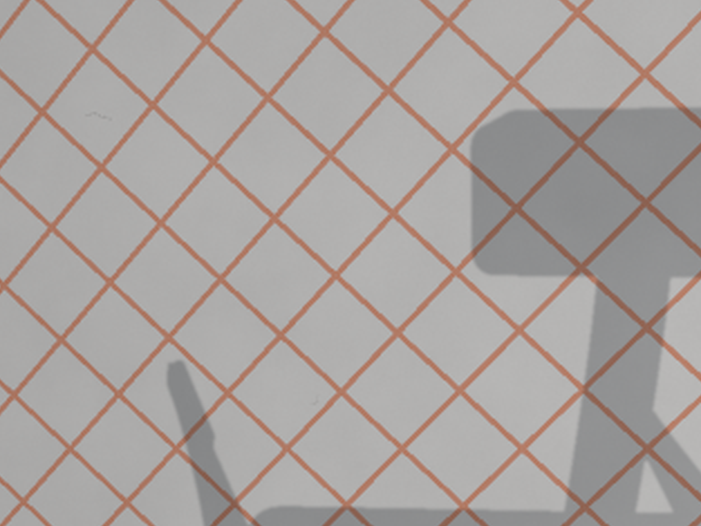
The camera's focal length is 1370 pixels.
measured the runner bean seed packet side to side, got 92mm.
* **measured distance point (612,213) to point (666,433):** 60mm
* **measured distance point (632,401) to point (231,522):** 117mm
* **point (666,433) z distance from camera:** 369mm
